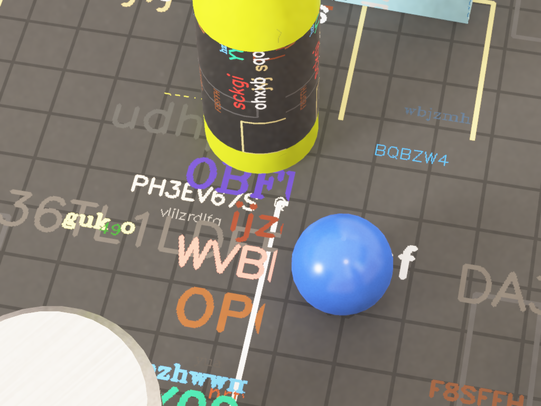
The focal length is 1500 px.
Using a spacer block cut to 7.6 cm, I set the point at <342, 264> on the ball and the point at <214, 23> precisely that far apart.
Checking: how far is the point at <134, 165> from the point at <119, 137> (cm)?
approximately 1.2 cm
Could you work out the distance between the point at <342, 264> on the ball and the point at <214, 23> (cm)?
7.6 cm
